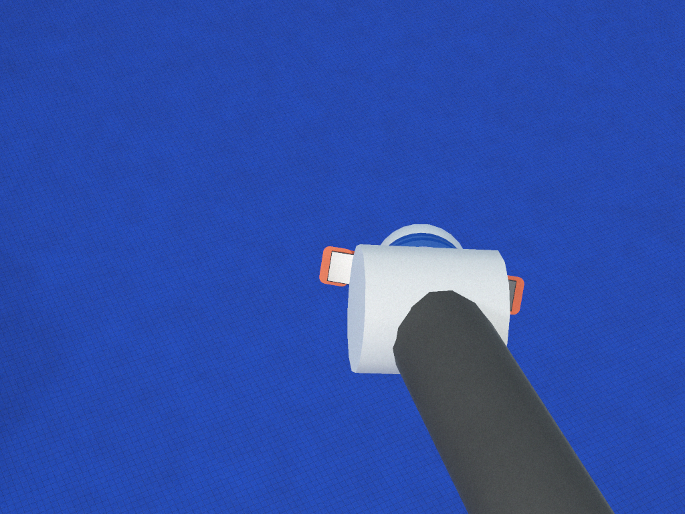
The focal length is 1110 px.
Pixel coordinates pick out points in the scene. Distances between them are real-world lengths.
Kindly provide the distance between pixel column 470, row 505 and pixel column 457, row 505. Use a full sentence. As the crow flies, pixel column 470, row 505 to pixel column 457, row 505 is 1.465 m.
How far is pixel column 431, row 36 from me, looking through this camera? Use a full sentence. The range from the camera to pixel column 431, row 36 is 2.643 m.
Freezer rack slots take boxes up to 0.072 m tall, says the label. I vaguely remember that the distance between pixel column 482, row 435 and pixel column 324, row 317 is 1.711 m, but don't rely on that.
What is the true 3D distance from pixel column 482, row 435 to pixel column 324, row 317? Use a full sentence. The distance from pixel column 482, row 435 to pixel column 324, row 317 is 1.647 m.
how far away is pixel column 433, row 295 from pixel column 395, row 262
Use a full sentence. A string stretched from pixel column 395, row 262 to pixel column 433, row 295 would measure 0.022 m.
